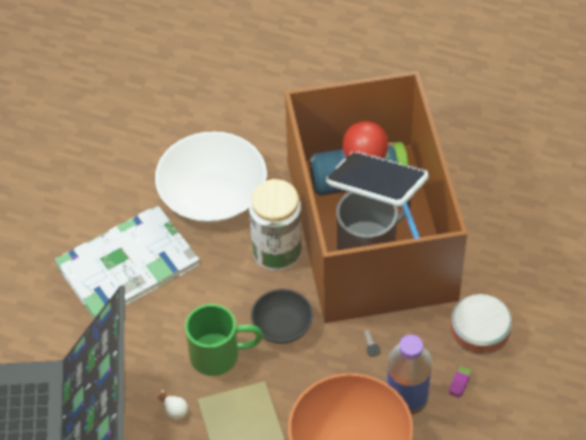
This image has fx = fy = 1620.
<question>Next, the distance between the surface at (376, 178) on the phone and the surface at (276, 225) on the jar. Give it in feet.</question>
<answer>Approximately 0.5 feet.</answer>
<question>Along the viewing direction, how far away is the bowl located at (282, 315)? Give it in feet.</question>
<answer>Approximately 7.7 feet.</answer>
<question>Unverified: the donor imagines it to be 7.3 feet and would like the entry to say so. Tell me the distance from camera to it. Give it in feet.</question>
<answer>Approximately 7.7 feet.</answer>
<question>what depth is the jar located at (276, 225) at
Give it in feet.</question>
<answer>Approximately 7.5 feet.</answer>
